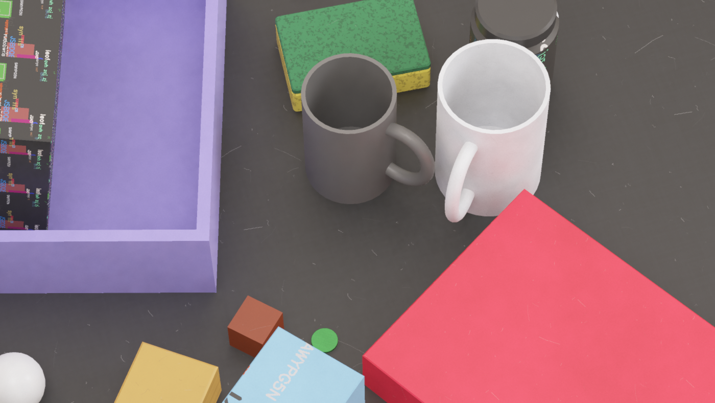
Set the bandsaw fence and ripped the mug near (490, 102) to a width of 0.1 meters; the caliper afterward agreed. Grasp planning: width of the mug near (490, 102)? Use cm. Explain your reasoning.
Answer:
Actual size ~ 10.0 cm (your figure)
Answer: 10.0 cm
